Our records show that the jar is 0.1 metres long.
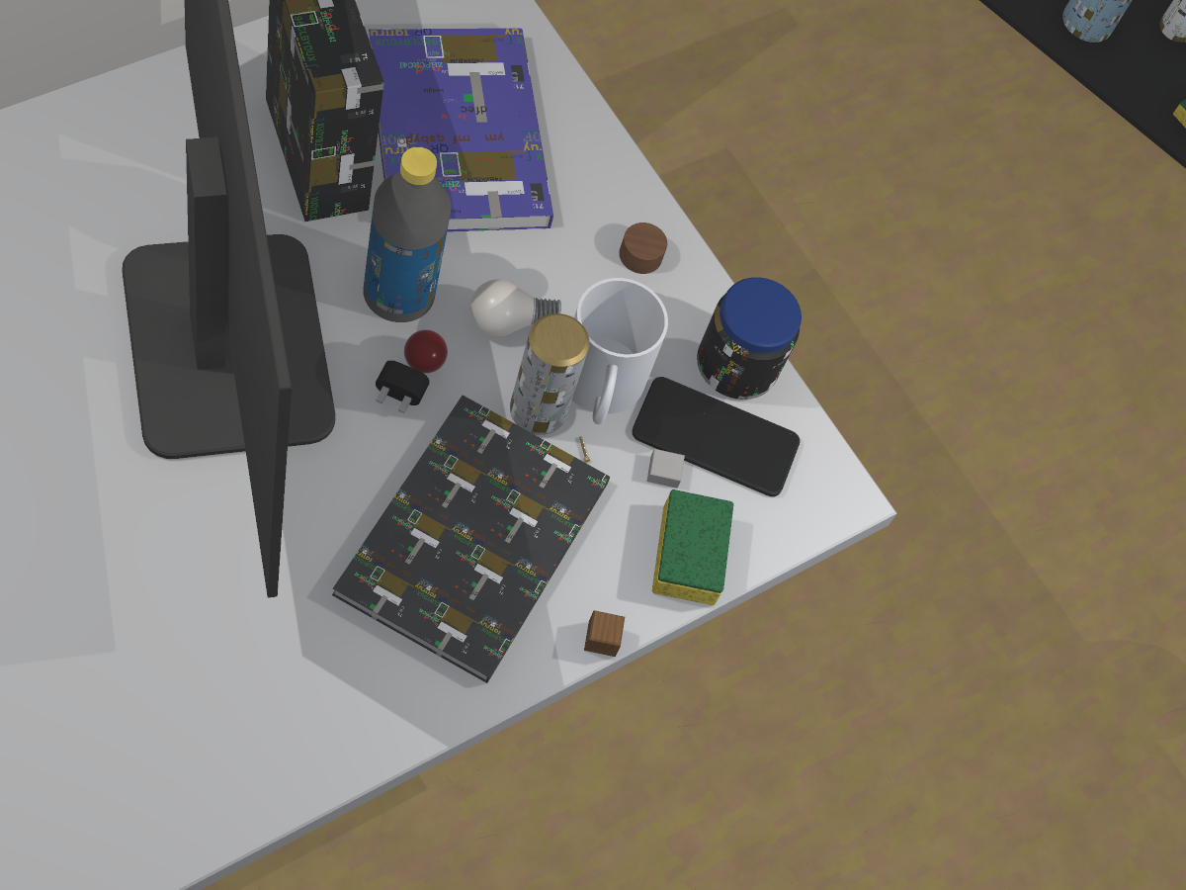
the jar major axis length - 0.1 metres
